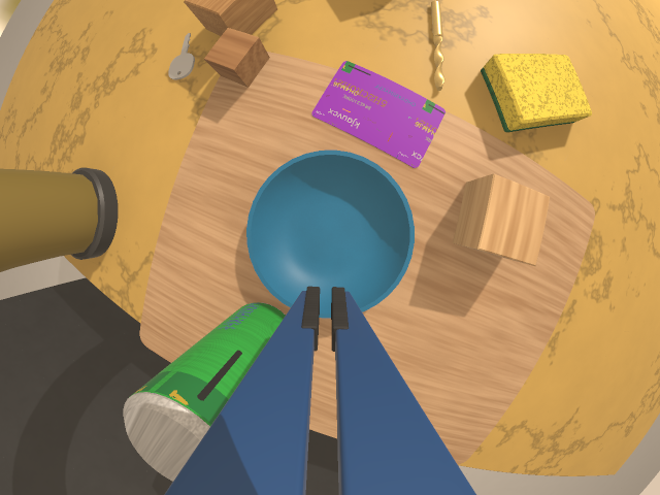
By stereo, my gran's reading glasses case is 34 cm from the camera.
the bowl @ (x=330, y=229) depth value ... 19.5 cm
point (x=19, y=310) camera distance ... 38.9 cm
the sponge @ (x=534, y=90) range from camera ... 14.9 cm
